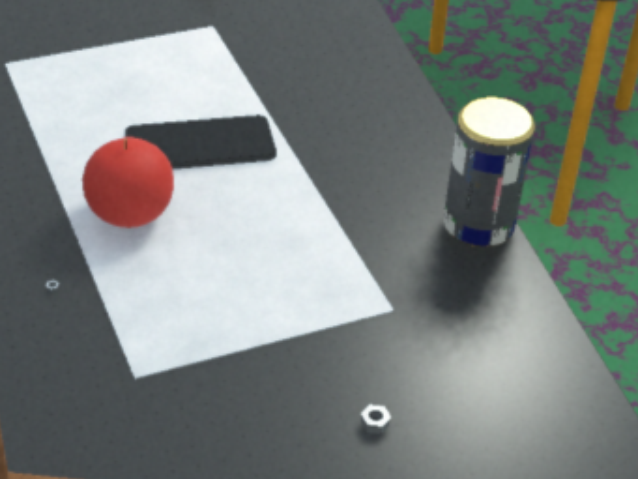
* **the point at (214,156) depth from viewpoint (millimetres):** 1243
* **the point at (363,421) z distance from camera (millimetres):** 1007
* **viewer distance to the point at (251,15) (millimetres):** 1452
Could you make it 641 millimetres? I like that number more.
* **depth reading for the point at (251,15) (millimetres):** 1452
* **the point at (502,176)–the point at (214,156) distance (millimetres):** 286
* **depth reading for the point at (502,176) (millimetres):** 1119
